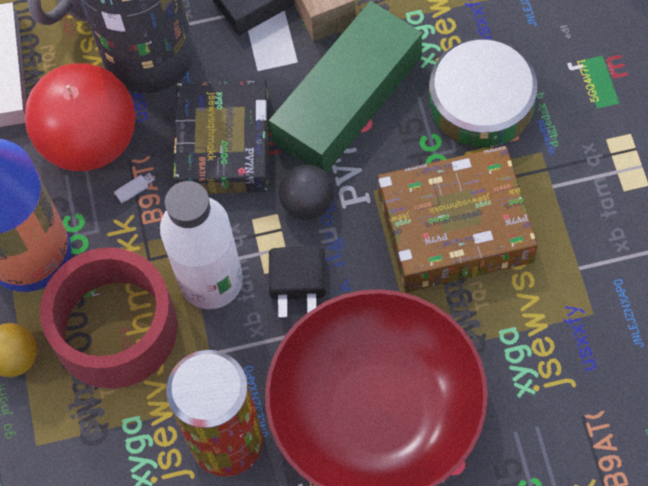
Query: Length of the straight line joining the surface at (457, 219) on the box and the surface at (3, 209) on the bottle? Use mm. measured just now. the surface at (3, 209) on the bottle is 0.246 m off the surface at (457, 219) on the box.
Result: 246 mm
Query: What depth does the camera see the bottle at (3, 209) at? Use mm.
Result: 785 mm
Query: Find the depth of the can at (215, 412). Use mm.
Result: 738 mm
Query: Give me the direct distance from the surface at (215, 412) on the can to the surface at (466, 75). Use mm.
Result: 269 mm
